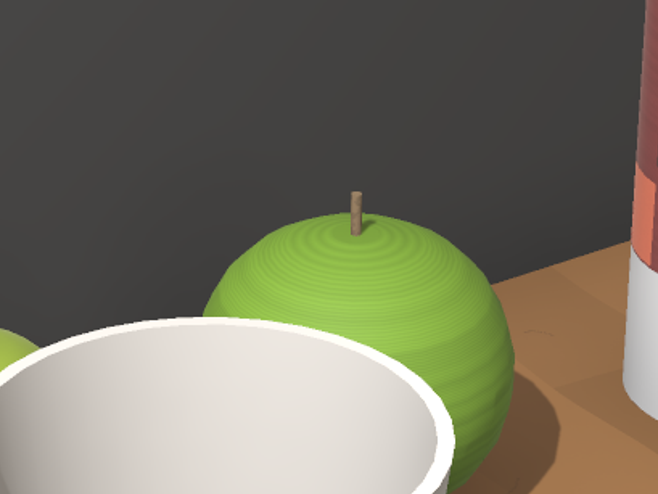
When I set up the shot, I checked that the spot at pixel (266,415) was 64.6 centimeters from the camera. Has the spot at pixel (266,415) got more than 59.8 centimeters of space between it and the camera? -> yes
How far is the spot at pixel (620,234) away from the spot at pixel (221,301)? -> 24.9 centimeters
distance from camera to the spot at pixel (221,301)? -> Depth: 78.7 centimeters.
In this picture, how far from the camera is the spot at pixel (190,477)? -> 65.3 centimeters.
